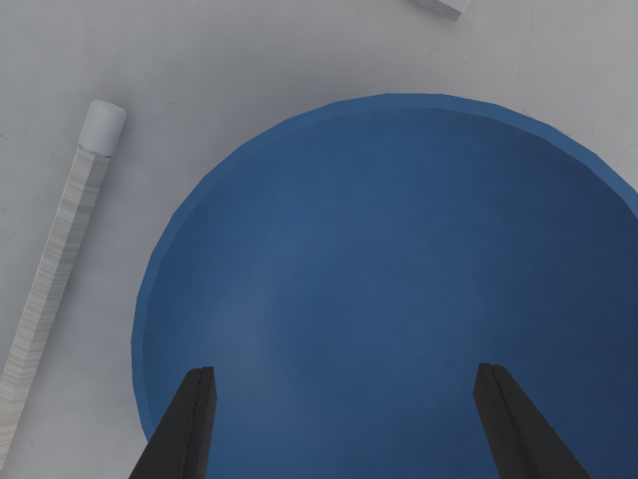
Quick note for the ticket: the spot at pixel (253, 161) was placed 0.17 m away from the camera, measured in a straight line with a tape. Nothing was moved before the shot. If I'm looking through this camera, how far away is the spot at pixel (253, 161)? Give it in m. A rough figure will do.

0.17

